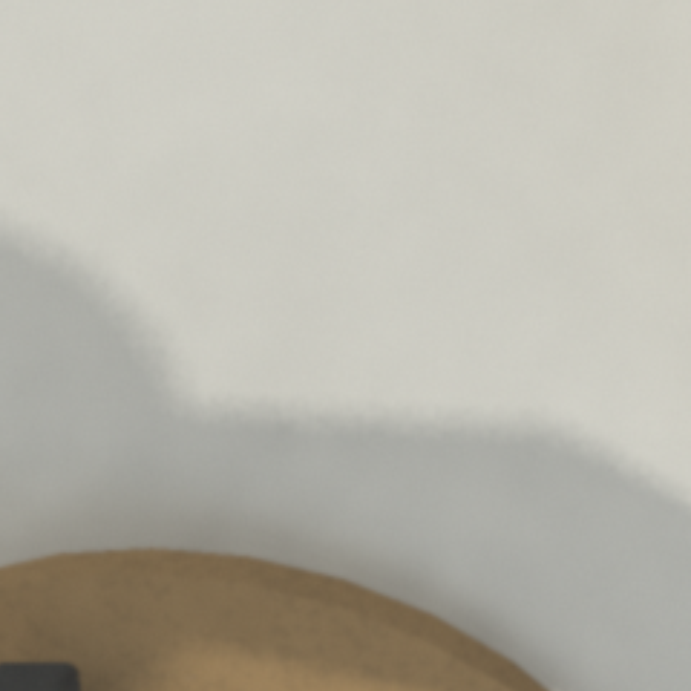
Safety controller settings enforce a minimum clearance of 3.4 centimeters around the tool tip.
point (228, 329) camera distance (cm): 8.2
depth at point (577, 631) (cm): 8.8
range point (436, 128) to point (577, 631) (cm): 4.8
